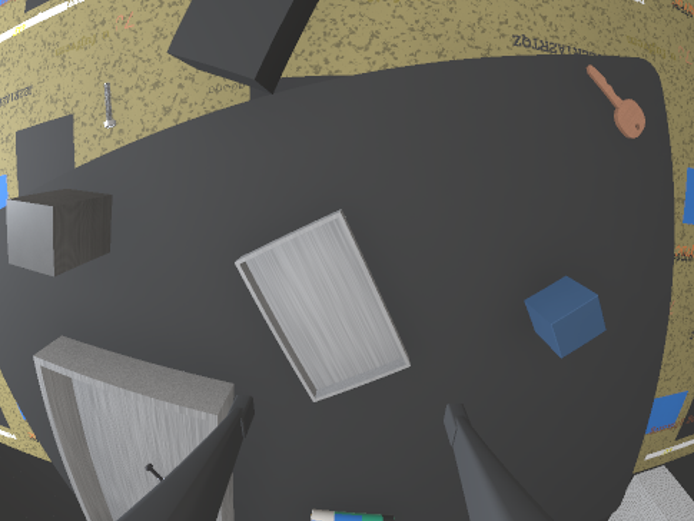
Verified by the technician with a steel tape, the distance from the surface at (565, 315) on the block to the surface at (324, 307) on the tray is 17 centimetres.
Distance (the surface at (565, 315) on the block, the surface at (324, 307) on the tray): 17 centimetres
